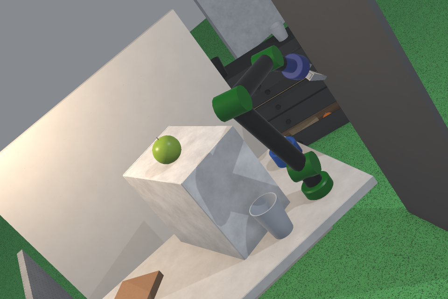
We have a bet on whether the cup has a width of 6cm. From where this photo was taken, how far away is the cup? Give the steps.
True size ~ 7.2 cm
Endpoints: (263, 226), (282, 206)
Apparent size = sqrt((282 - 263)**2 + (226 - 206)**2) = 28 px
Focal length ~ 630 px
Distance from the camera = focal length * true size / apparent size = 630 * 7.2 / 28 = 162.0 cm
